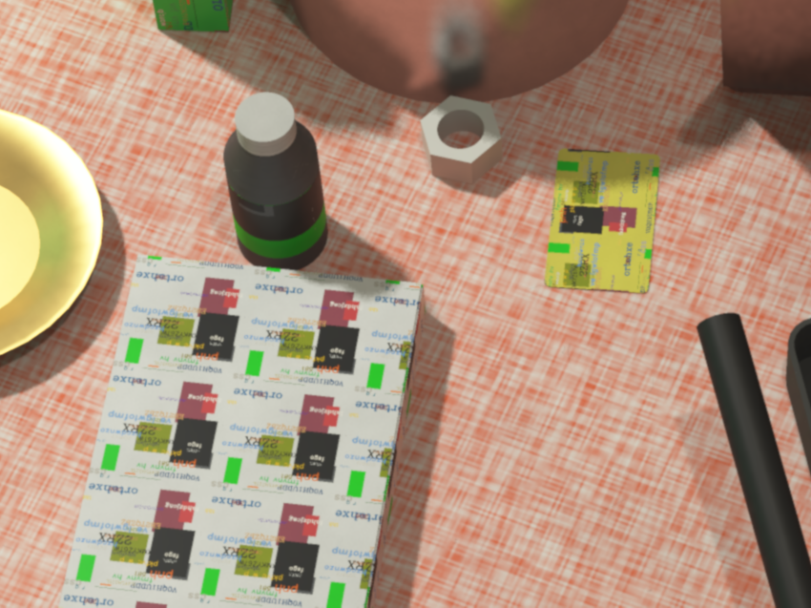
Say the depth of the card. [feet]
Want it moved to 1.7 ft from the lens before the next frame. approx. 6.5 ft
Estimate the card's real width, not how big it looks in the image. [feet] approx. 0.2 ft
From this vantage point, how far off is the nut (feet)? approx. 6.6 ft
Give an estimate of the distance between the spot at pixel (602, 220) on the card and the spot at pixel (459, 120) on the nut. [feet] approx. 0.3 ft
